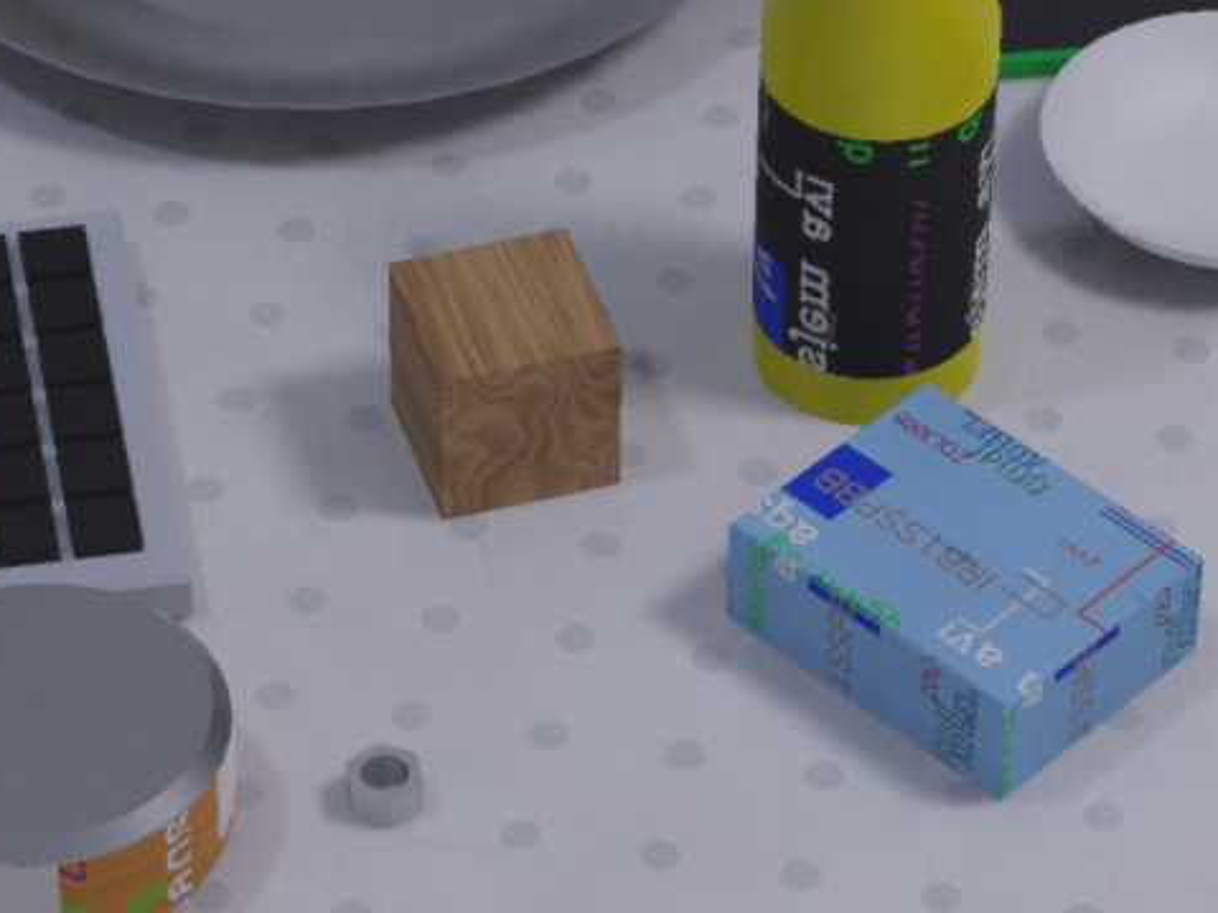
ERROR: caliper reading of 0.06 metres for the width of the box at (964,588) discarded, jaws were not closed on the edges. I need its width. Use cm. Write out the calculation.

Depth: about 151.9 cm
Edges: (798, 475), (1129, 698)
Span in the image = sqrt((1129 - 798)^2 + (698 - 475)^2) = 399 px
Focal length: about 6800 px
Physical span = depth * span in the image / focal length = 151.9 * 399 / 6800 = 8.9 cm
